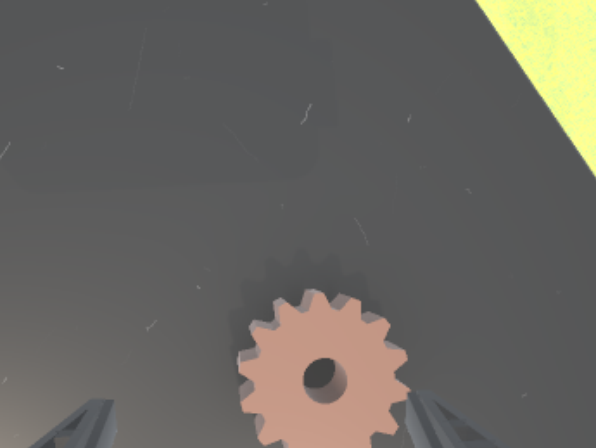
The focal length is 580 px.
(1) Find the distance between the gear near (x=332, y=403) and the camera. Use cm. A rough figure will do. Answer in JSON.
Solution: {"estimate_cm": 18}
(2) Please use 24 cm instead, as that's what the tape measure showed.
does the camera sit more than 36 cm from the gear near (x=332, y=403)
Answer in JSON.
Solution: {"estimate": false}
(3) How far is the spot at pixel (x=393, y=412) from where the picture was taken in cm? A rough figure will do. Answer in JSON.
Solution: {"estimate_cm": 27}
